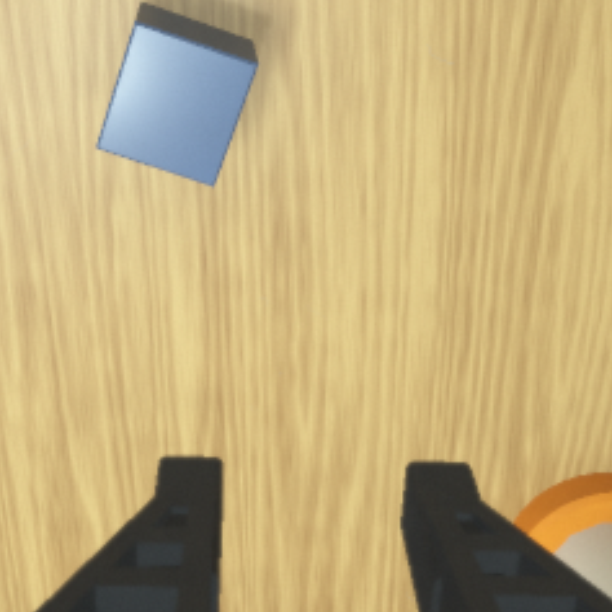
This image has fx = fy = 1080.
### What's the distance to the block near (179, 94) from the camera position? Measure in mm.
approx. 395 millimetres

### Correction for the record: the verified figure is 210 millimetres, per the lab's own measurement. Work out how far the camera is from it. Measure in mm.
210 millimetres

